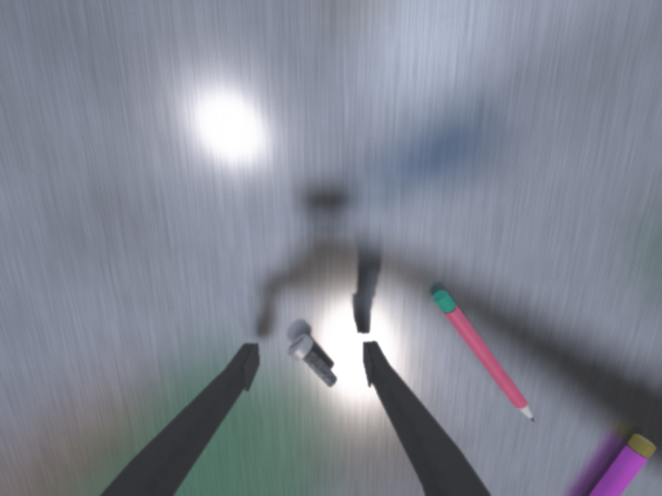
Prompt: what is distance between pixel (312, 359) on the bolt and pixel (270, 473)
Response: 10.2 cm.

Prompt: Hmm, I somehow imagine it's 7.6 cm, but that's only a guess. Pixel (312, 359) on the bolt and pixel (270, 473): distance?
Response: 10.2 cm.

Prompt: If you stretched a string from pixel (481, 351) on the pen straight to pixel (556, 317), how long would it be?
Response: 5.4 cm.

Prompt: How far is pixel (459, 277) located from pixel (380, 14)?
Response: 14.4 cm.

